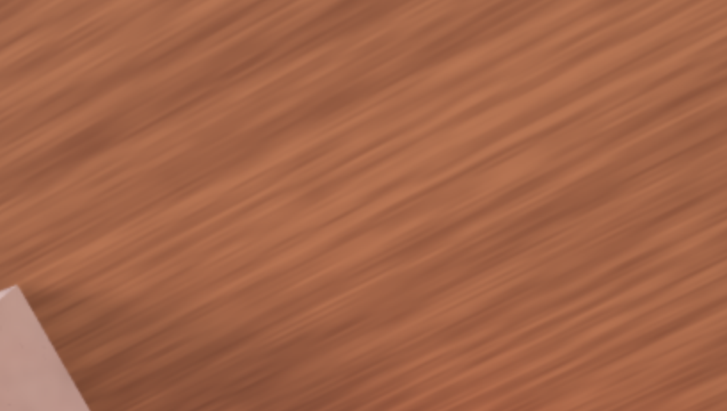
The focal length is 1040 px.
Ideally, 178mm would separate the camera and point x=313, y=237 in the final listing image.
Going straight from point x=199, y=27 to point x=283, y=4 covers 15mm.
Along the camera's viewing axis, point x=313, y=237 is 188mm out.
